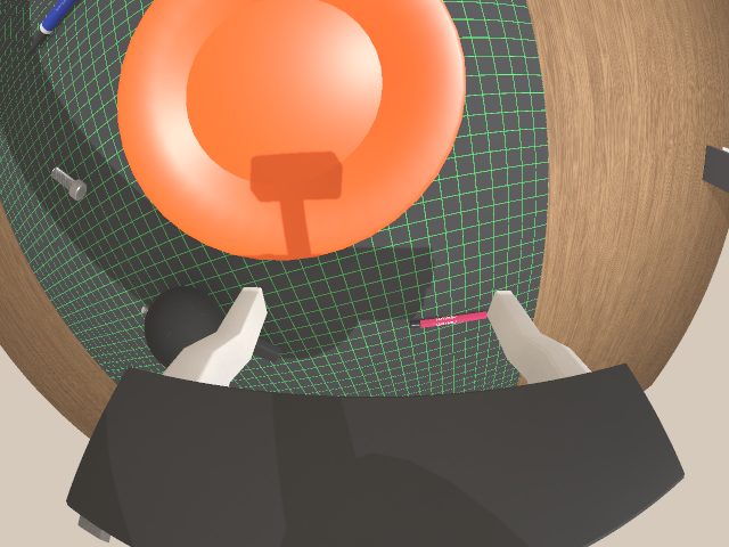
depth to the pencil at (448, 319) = 9.4 inches.
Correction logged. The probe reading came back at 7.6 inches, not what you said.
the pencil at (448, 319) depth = 7.6 inches.
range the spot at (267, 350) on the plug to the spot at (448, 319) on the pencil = 5.1 inches.
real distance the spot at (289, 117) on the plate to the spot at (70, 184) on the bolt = 6.1 inches.
